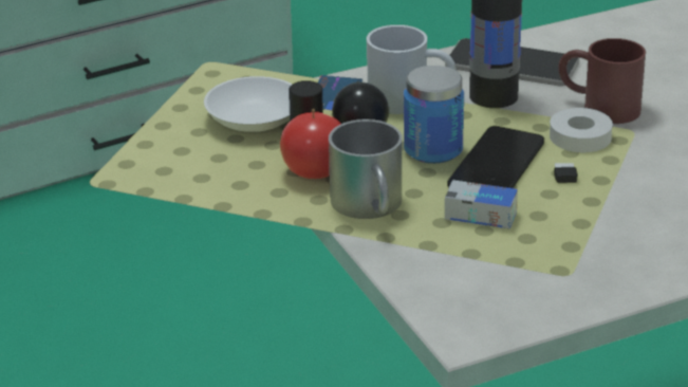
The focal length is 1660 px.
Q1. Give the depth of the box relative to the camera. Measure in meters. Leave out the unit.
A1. 1.75

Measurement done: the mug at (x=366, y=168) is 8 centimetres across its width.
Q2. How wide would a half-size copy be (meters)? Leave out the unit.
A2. 0.04

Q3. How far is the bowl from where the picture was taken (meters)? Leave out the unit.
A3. 2.09

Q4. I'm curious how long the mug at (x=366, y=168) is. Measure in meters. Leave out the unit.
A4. 0.12

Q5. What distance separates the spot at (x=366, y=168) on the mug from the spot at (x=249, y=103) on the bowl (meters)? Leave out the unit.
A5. 0.31

